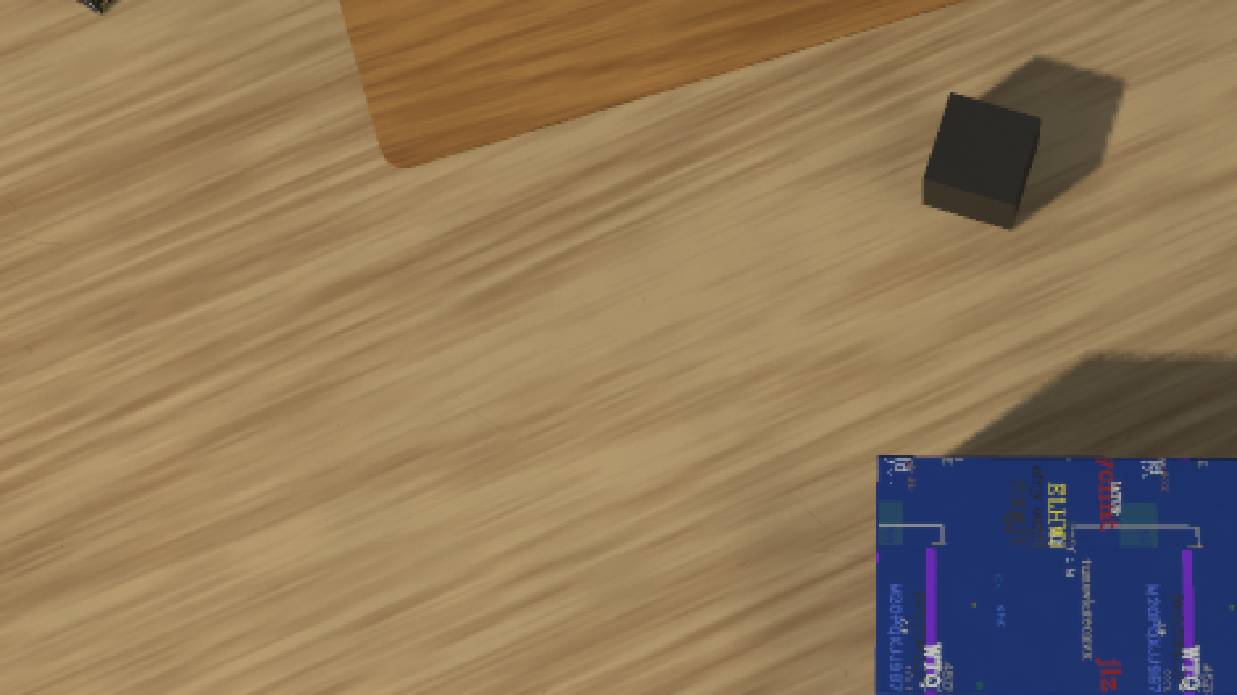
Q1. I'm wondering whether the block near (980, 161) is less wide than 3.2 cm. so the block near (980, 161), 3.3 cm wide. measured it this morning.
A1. nope

